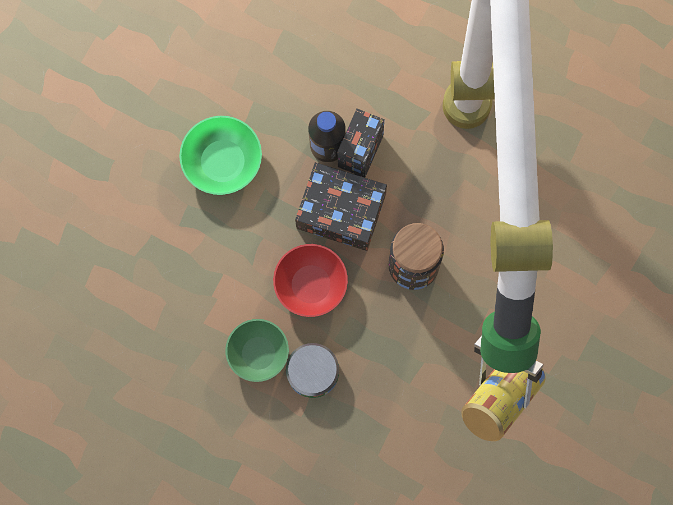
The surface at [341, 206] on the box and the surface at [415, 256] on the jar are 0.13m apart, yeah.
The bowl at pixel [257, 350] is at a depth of 1.59m.
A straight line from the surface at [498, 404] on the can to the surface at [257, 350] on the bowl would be 0.39m long.
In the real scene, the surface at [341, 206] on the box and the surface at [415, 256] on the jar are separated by 0.13m, point to point.
